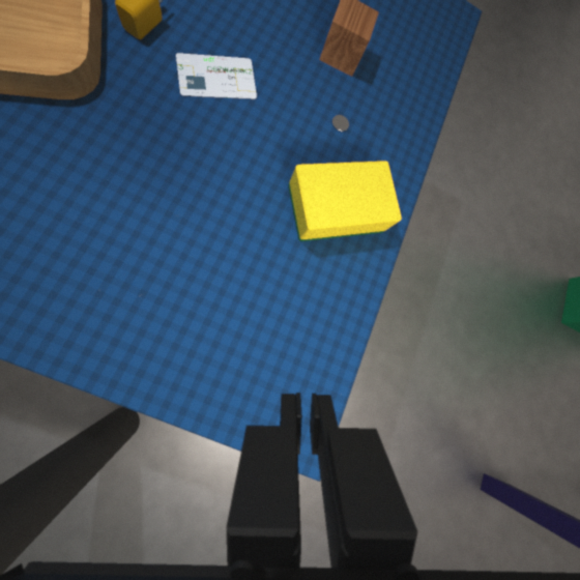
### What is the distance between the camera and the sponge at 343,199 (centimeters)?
30.1

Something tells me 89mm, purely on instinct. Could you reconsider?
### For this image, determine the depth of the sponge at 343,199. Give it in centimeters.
30.1

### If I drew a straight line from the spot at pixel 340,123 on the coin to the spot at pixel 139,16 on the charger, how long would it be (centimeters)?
24.1

